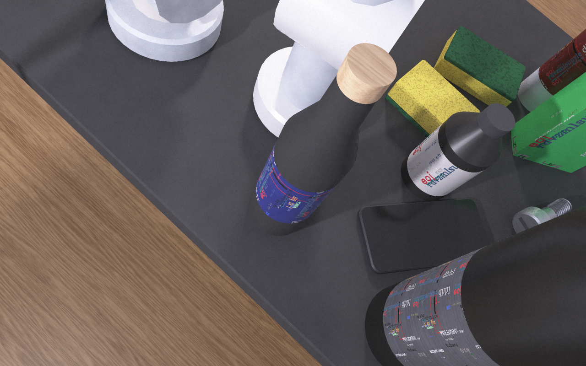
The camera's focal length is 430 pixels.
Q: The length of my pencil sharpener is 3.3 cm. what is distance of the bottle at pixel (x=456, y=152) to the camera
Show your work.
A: Real size ≈ 13.6 cm
Edges: (404, 184), (511, 113)
Apparent size = √((511 − 404)² + (184 − 113)²) = 128 px
Distance = focal length × real size / apparent size = 430 × 13.6 / 128 = 45.7 cm
